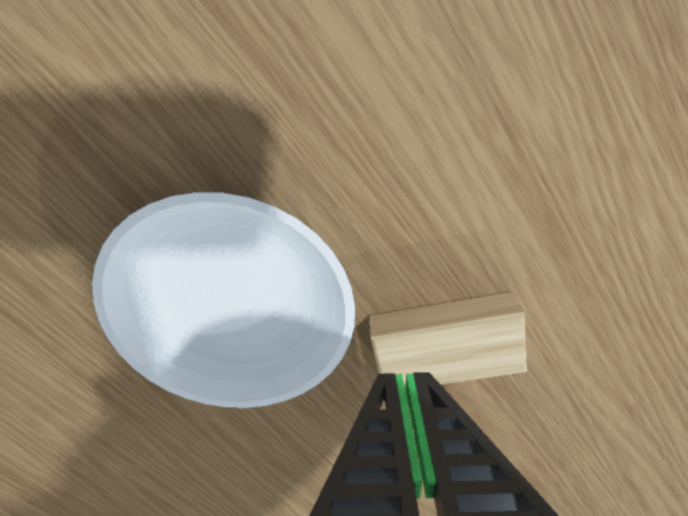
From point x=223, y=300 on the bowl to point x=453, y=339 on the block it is 0.082 m.
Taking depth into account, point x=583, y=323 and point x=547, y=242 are 0.039 m apart.
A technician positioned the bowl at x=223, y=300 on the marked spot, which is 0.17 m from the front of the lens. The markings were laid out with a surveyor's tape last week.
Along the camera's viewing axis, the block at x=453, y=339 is 0.164 m out.
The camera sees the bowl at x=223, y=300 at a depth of 0.17 m.
